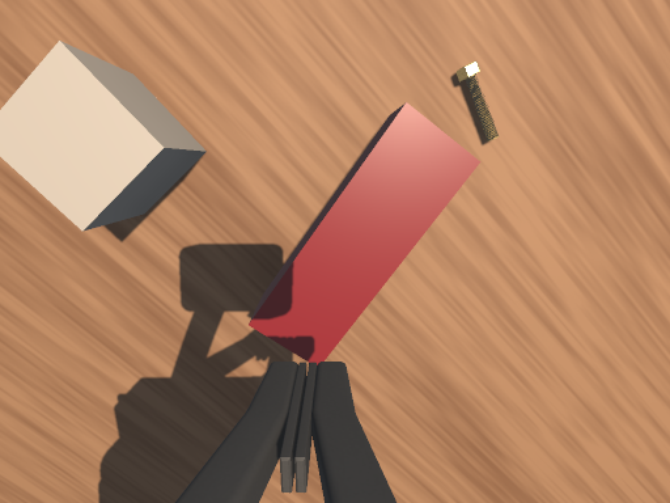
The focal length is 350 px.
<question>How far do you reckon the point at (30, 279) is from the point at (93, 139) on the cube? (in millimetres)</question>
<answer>114</answer>
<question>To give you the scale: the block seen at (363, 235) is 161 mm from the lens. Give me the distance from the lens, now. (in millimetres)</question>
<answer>161</answer>
